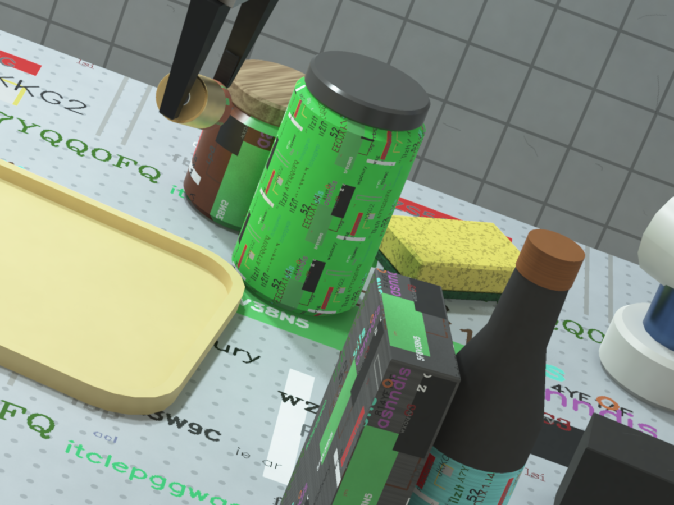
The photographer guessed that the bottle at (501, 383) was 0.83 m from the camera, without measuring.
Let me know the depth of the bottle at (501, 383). 1.24 m or so.
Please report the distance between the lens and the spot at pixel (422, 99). Looks like 1.56 m.
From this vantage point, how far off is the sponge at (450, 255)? Somewhere near 1.68 m.
